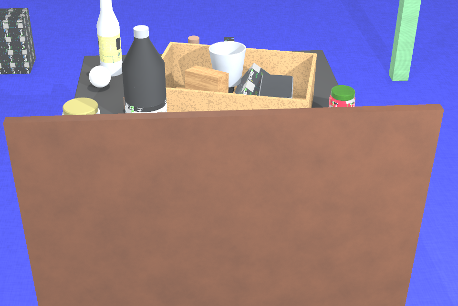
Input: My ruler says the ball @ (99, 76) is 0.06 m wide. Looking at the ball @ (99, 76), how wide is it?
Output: 0.06 m.
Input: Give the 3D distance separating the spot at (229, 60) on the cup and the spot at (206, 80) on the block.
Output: 0.08 m.
